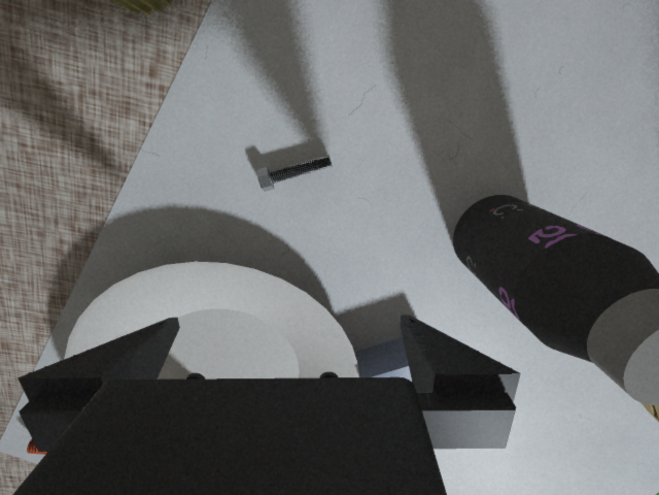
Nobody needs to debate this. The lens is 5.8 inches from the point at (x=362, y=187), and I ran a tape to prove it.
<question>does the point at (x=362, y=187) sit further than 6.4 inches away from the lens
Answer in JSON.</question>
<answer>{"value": false}</answer>
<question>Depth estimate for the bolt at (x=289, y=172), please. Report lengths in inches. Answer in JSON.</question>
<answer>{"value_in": 5.4}</answer>
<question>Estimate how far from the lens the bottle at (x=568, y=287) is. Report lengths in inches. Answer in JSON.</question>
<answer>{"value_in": 3.7}</answer>
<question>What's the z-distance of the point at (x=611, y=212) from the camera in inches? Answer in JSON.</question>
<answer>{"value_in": 6.2}</answer>
